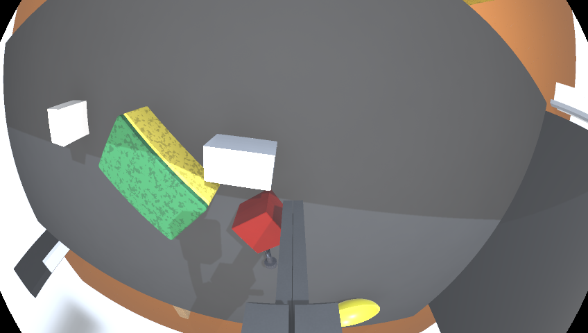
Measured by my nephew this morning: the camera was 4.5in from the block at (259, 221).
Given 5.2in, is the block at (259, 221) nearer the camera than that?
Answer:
Yes
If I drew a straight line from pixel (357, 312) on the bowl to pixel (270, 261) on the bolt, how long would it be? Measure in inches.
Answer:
7.3in
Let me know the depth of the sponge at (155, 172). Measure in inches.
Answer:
That's 3.8in.
